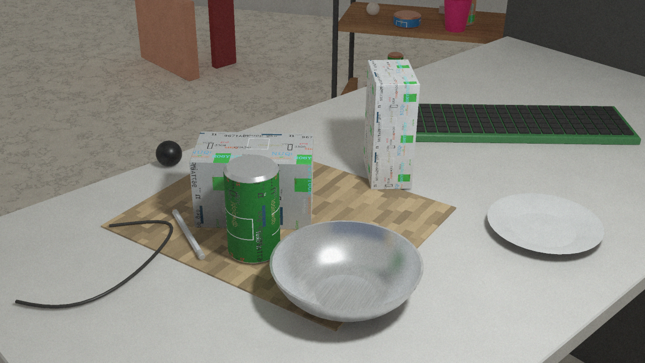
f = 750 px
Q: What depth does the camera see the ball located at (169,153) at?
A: 113 cm.
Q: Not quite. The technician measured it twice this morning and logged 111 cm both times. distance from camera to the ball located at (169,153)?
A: 111 cm.
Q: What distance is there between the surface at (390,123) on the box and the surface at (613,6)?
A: 71 cm.
